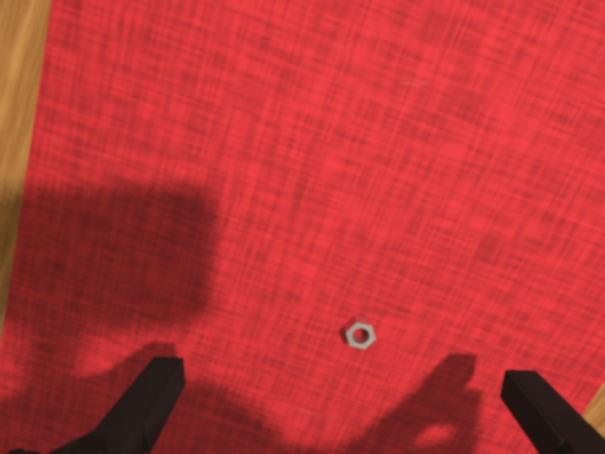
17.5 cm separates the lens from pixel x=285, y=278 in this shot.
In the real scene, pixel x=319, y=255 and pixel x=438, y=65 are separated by 9.8 cm, point to point.
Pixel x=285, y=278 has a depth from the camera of 17.5 cm.
